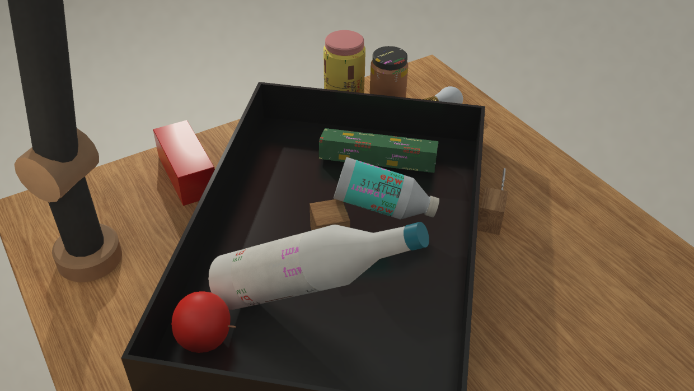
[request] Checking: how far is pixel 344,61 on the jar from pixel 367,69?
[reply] About 1.359 m apart.
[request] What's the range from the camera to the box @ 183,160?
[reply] It's about 1.132 m away.
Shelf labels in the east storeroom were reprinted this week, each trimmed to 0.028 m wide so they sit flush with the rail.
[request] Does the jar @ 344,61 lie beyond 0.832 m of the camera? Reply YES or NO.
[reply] YES
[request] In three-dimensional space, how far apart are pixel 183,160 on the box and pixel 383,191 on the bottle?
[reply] 0.33 m
